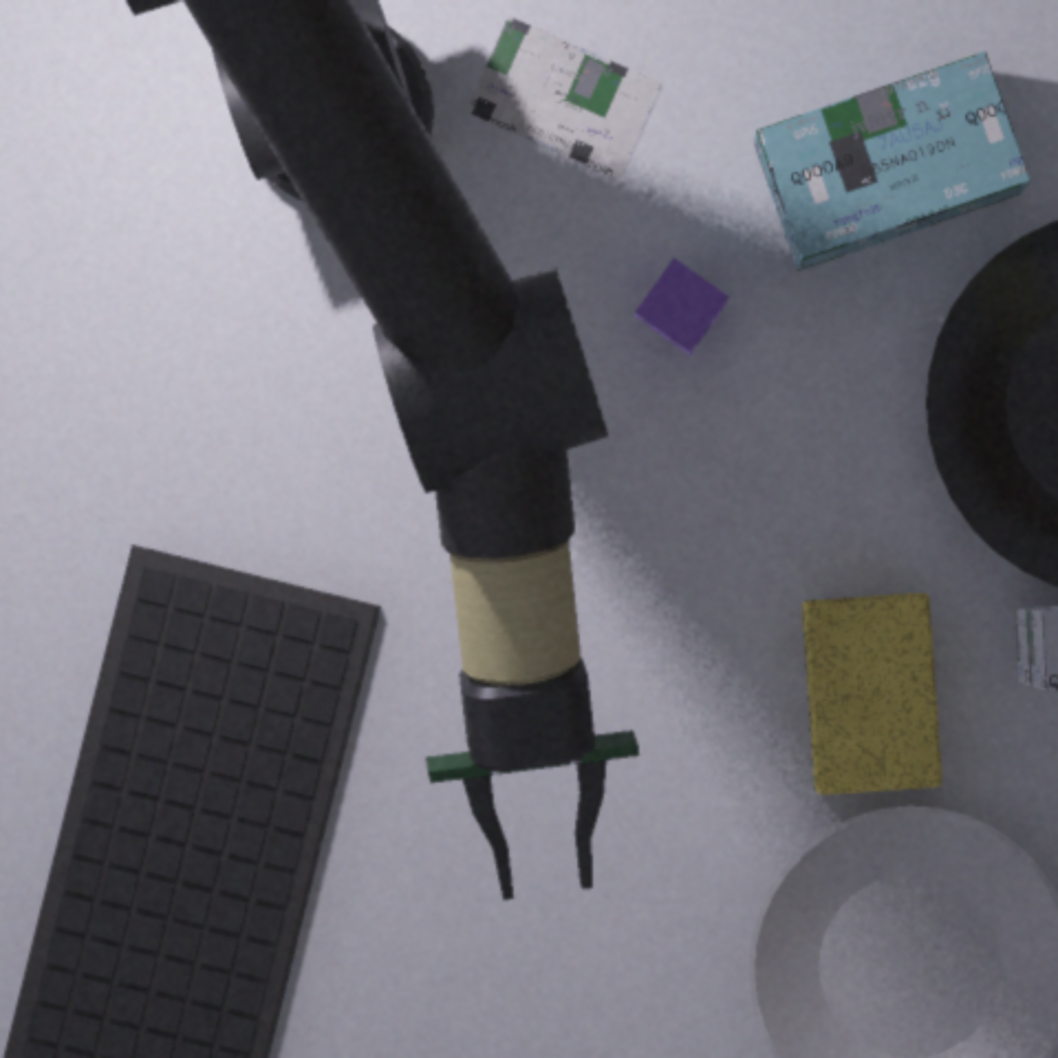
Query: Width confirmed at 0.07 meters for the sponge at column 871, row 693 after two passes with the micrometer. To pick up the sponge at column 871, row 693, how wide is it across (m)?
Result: 0.07 meters
